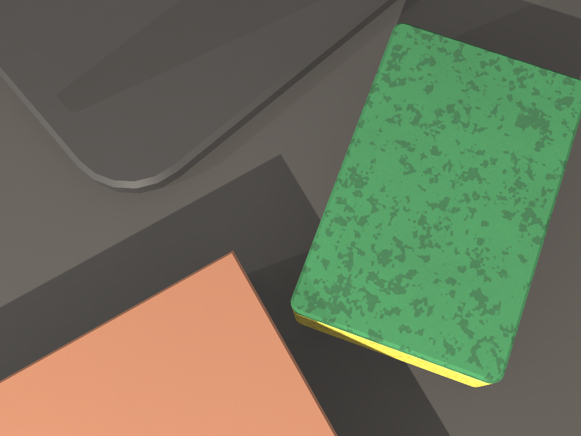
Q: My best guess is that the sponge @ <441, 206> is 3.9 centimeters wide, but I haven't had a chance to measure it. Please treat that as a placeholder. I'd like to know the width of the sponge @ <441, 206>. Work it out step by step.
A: Distance: about 24.5 cm
Endpoints: (340, 171), (543, 238)
Size in pixels = sqrt((543 - 340)^2 + (238 - 171)^2) = 214 px
Focal length: about 760 px
Physical size = distance * size in pixels / focal length = 24.5 * 214 / 760 = 6.9 cm
